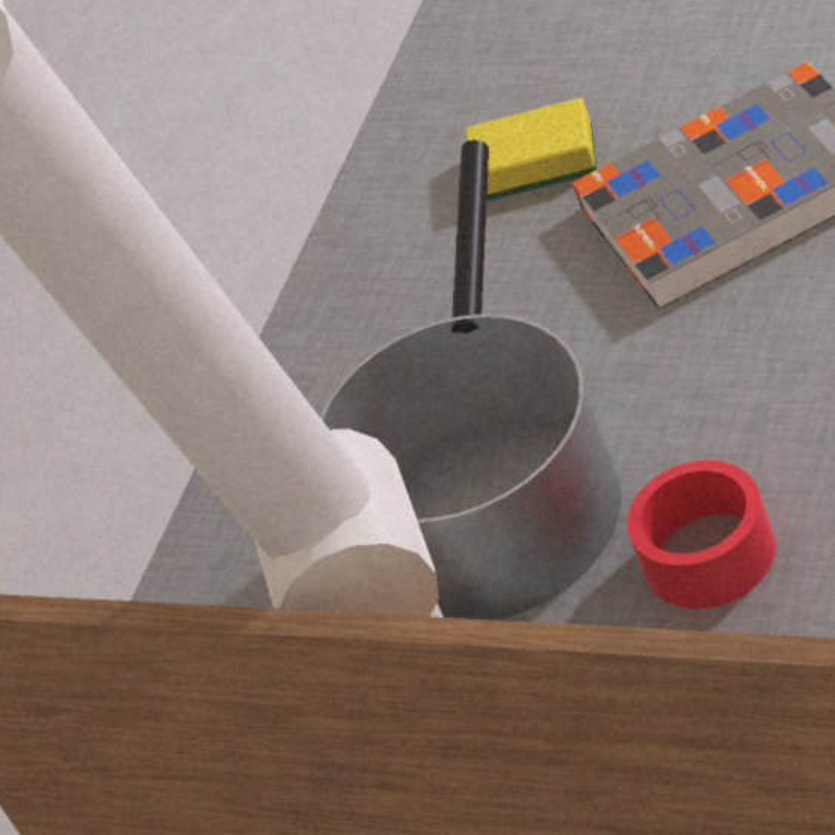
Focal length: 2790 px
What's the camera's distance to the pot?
2.12 m
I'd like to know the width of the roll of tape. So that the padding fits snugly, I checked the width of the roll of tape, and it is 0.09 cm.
I think there's been a mix-up: it looks like 0.09 m, not 0.09 cm.
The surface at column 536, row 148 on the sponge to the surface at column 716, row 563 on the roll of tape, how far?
0.51 m
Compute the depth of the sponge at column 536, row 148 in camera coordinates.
2.31 m
